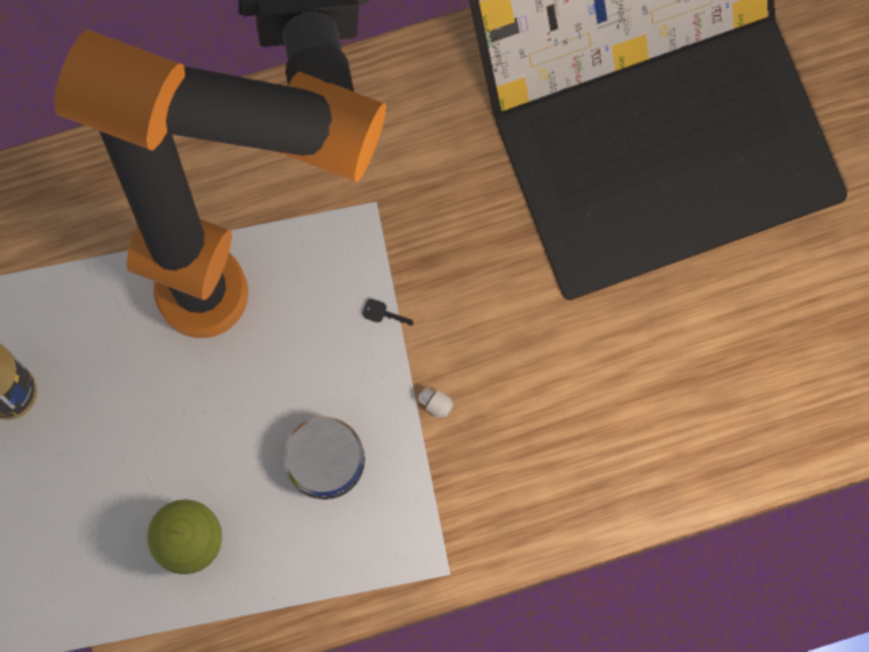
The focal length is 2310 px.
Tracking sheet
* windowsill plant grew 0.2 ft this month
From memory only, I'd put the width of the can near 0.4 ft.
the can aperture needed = 0.3 ft
